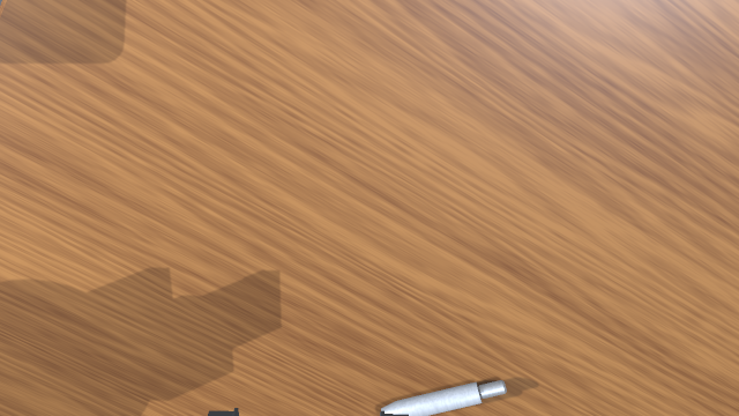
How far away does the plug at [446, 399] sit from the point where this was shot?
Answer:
I'd say 25.9 centimeters.
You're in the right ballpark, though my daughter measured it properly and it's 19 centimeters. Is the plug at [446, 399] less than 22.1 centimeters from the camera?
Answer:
yep
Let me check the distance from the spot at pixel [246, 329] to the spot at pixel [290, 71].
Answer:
I get 7.7 centimeters.
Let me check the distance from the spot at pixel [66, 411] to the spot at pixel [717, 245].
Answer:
I get 19.8 centimeters.
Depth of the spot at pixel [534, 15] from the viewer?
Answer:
Depth: 14.8 centimeters.
